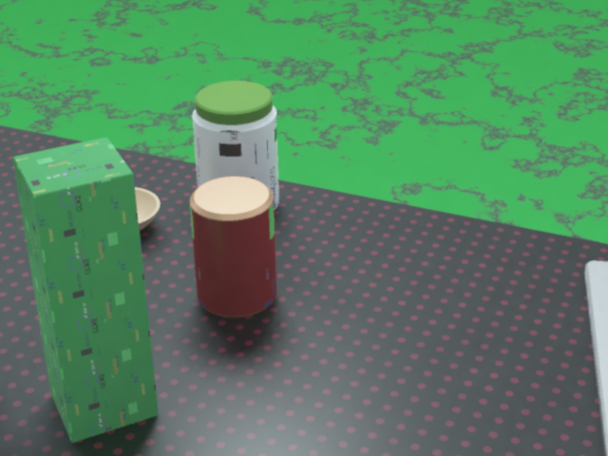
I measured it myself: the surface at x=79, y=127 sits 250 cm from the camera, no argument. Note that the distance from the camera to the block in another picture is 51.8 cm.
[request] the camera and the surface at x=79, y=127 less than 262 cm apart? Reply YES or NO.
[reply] YES
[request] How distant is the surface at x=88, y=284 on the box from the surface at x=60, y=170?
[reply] 7.5 cm
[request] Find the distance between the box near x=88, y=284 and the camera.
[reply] 69.9 cm
